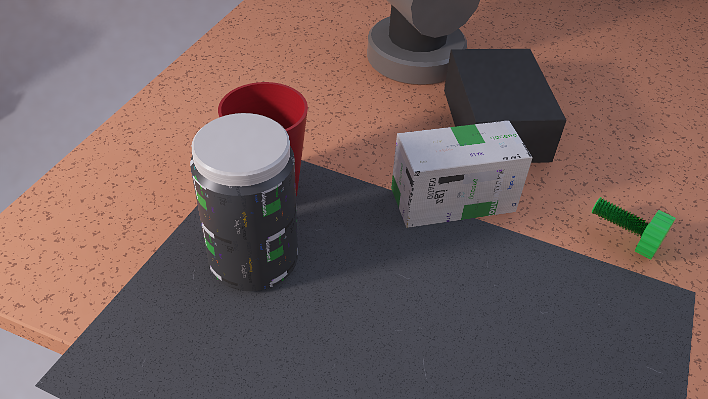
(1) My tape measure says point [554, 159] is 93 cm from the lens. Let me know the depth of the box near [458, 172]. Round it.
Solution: 77 cm
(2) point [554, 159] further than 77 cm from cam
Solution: yes
